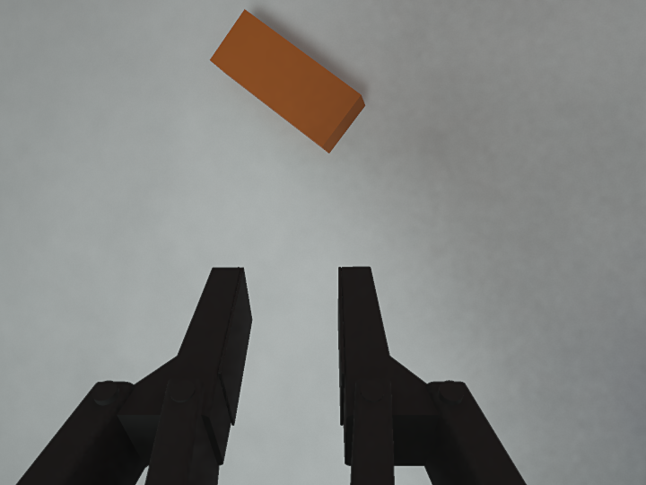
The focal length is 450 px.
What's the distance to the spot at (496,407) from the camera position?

27.3 cm.

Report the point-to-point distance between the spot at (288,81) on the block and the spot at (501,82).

12.9 cm.

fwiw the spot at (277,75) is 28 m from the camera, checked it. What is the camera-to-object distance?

28 m can't be right. It looks like about 27.6 cm.

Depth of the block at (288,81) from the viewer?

27.5 cm.

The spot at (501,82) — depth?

27.1 cm.

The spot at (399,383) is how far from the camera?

9.1 cm.

